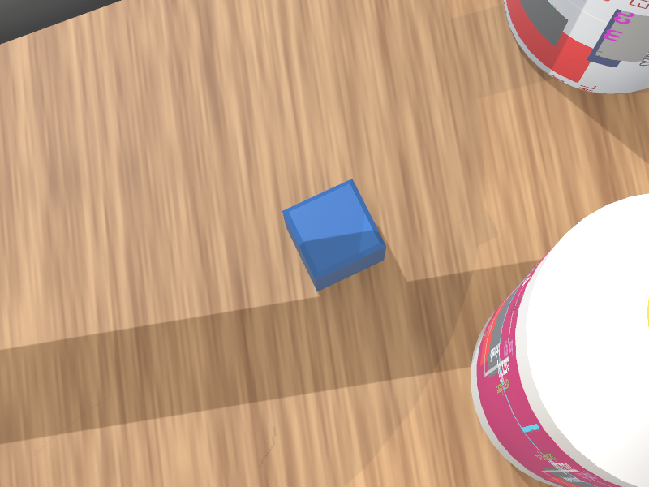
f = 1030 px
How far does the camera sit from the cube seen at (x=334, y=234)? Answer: Roughly 297 millimetres from the viewpoint.
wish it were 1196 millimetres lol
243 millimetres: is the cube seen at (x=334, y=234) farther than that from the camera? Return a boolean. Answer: True
